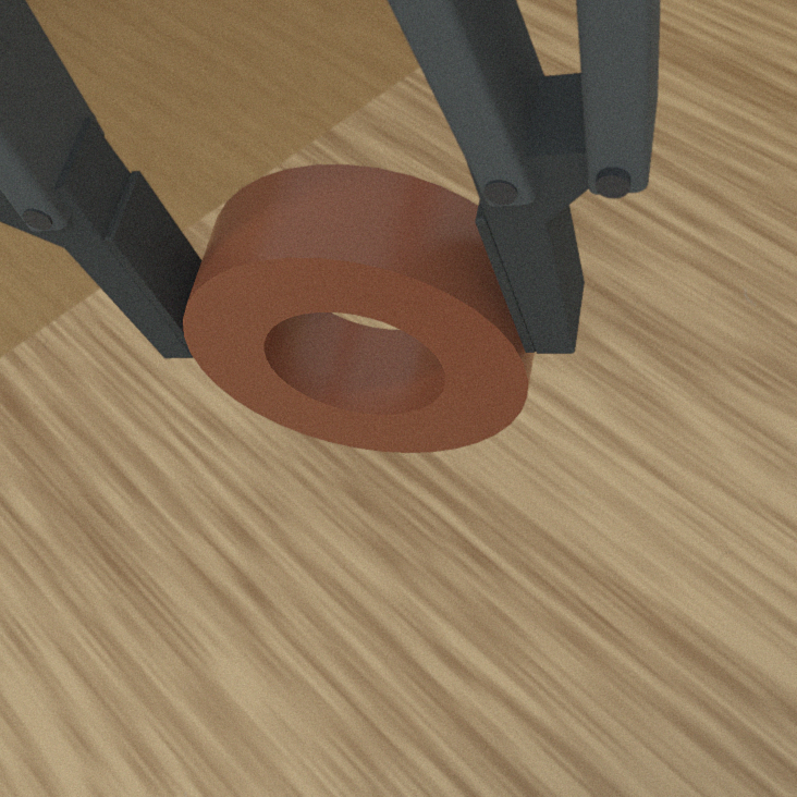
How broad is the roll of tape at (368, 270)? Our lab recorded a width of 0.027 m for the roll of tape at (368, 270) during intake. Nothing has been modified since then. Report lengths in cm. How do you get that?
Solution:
Physical size ~ 2.7 cm (your figure)
Answer: 2.7 cm
